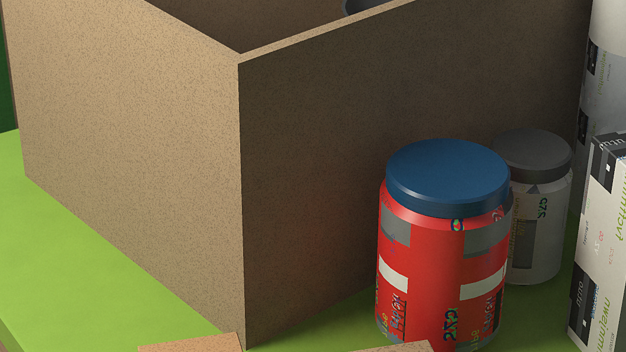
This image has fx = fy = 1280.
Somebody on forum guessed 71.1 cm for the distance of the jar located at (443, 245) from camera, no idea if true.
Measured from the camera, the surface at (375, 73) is 85 cm away.
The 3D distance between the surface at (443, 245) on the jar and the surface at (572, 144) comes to 27.2 cm.
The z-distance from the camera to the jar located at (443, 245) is 81.8 cm.
